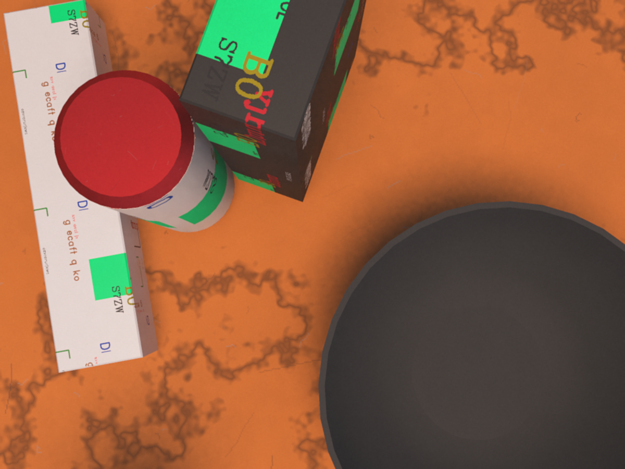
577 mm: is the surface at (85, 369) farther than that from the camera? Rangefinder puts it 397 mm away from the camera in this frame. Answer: No
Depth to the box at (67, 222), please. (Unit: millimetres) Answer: Around 365 mm
